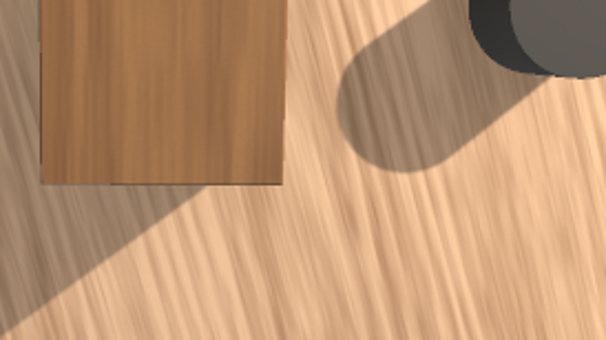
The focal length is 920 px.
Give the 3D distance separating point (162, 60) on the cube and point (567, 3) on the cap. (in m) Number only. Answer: 0.1
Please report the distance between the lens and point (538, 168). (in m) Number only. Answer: 0.264
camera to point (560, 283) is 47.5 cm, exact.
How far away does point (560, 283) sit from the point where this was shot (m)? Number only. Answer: 0.475
